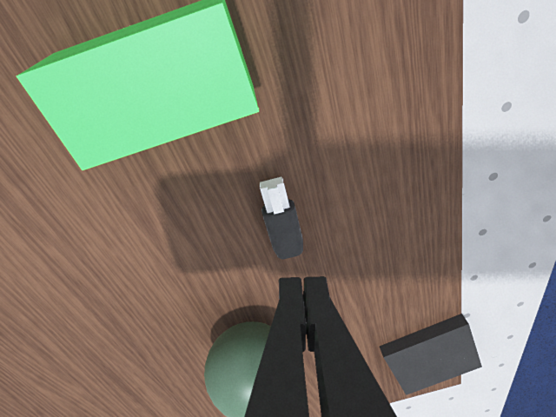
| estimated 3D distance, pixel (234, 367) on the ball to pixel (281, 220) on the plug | 9 cm |
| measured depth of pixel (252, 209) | 20 cm |
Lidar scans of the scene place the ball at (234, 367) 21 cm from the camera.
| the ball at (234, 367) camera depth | 21 cm |
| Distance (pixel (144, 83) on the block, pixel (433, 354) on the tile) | 28 cm |
